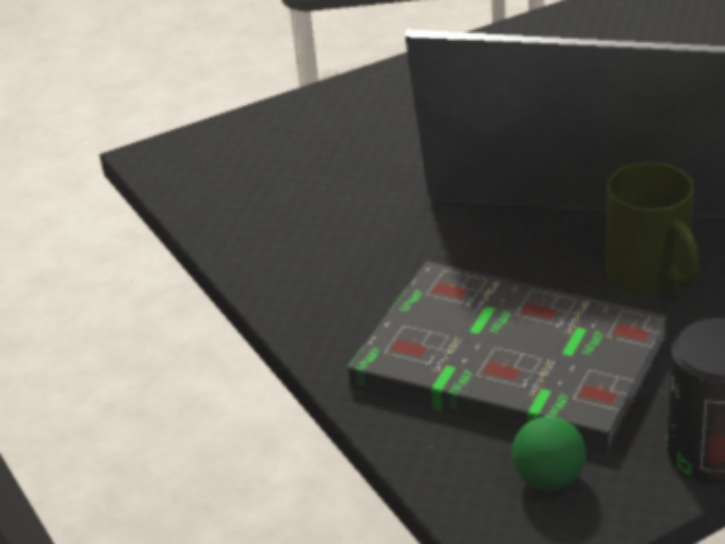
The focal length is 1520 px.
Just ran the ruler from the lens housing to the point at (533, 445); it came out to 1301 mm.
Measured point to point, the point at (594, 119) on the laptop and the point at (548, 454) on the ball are 425 mm apart.
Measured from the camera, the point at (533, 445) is 1301 mm away.
